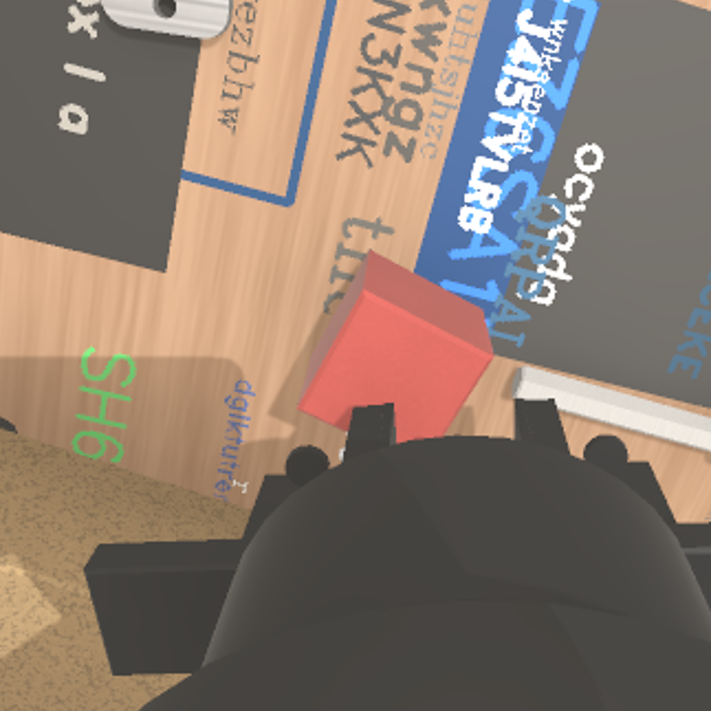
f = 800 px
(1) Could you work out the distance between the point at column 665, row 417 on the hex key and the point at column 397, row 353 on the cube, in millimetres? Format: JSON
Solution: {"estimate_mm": 65}
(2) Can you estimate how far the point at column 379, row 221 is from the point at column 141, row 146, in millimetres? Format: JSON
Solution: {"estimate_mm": 46}
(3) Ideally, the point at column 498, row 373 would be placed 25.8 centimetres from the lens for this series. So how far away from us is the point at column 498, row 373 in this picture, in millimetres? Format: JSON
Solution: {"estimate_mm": 170}
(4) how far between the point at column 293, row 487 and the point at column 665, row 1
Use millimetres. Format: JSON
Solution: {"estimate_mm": 107}
